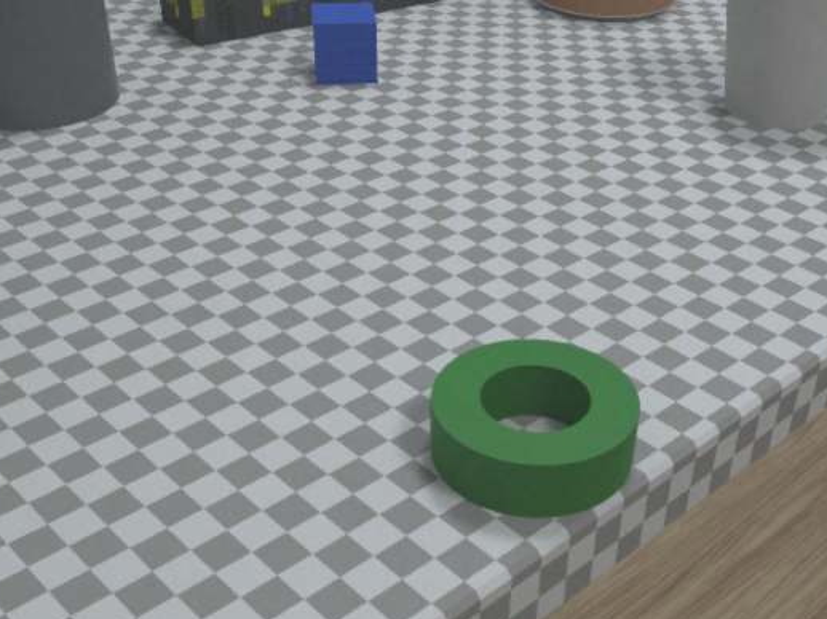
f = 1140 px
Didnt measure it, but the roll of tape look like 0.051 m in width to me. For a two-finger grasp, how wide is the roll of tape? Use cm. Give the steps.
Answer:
Depth ~ 31.7 cm
Edge pixels: (431, 428), (636, 428)
Span in pixels = 636 - 431 = 205 px
True span = depth * span in pixels / focal length = 31.7 * 205 / 1140 = 5.7 cm
